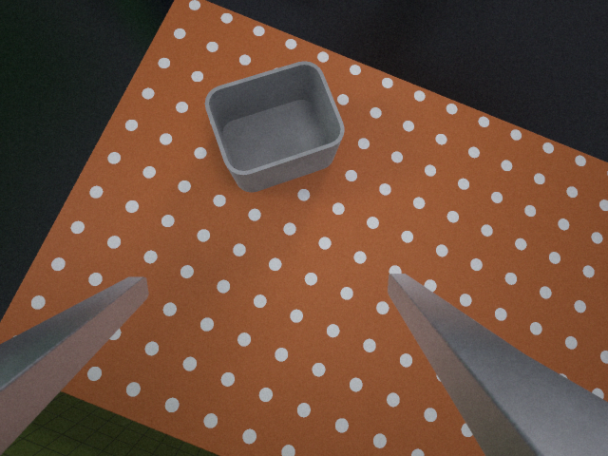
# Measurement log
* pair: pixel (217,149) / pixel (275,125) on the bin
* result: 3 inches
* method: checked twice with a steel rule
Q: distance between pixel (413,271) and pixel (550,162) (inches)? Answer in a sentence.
The segment joining pixel (413,271) and pixel (550,162) has a length of 9 inches.
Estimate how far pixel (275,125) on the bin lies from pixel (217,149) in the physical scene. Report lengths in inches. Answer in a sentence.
The straight-line distance between pixel (275,125) on the bin and pixel (217,149) is 3 inches.
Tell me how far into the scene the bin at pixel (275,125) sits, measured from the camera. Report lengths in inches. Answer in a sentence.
Relative to the camera, the bin at pixel (275,125) sits at a depth of 14 inches.
